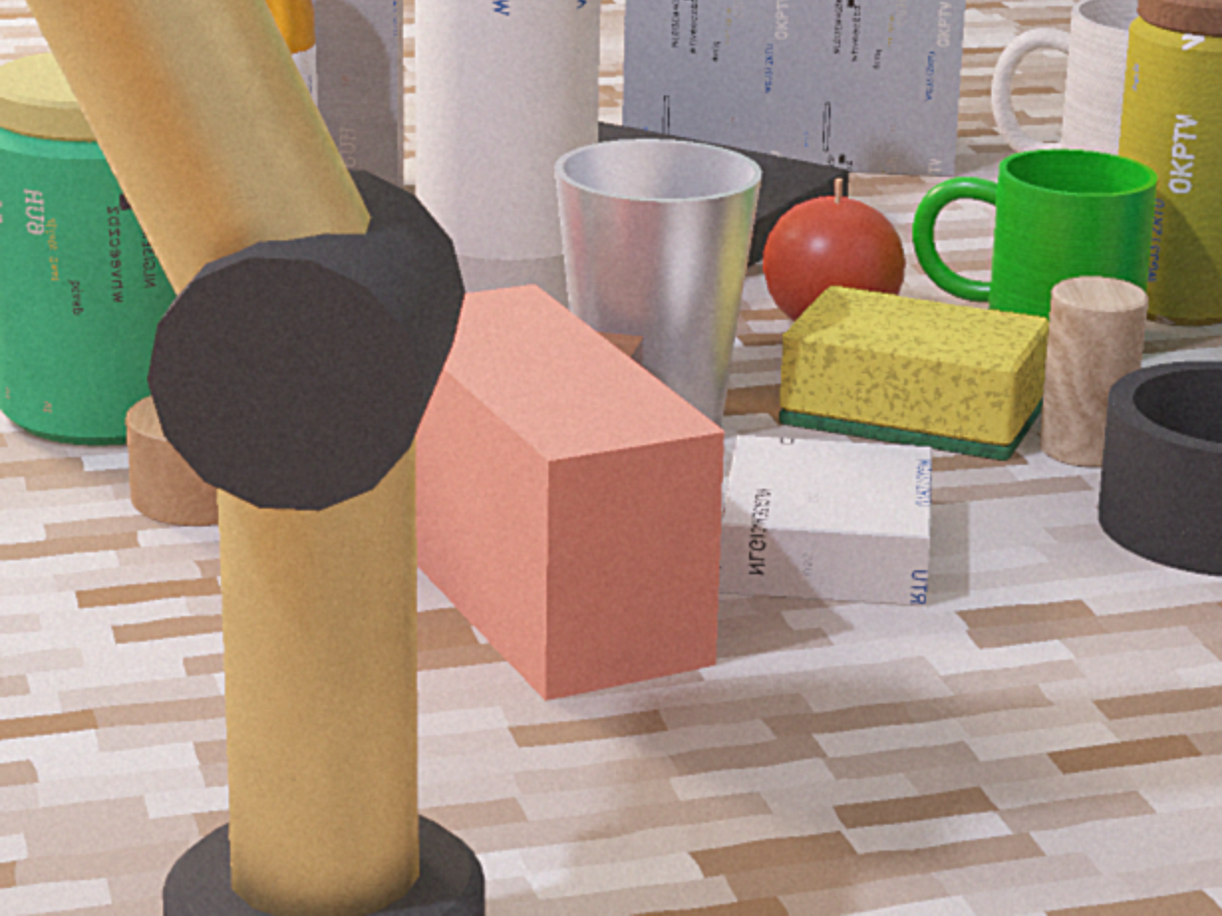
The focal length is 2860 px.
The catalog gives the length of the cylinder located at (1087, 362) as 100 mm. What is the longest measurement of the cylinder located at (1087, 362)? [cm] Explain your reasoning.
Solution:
True size = 10.0 cm (from the question)
So the length is 10.0 cm.
